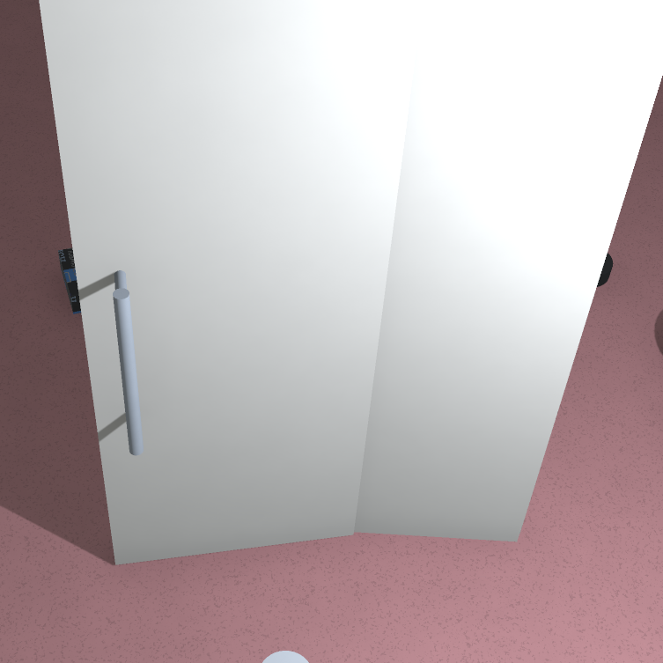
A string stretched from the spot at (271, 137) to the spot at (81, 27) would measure 5.4 in.
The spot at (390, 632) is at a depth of 37.1 in.
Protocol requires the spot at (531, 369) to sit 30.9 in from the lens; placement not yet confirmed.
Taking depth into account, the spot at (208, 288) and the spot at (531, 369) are 10.7 in apart.
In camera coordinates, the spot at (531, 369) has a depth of 33.5 in.
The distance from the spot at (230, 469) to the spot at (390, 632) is 8 in.
